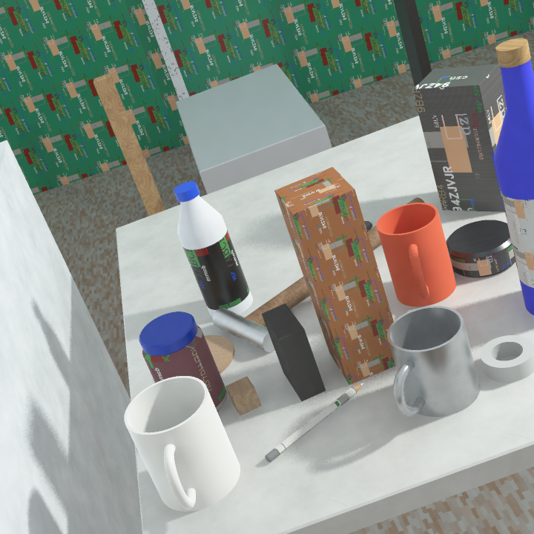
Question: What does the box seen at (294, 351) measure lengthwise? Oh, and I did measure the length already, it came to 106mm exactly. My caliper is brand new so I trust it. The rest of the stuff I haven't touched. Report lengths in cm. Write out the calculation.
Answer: True size = 10.6 cm (your figure)
No estimate is needed, so the answer is 10.6 cm.
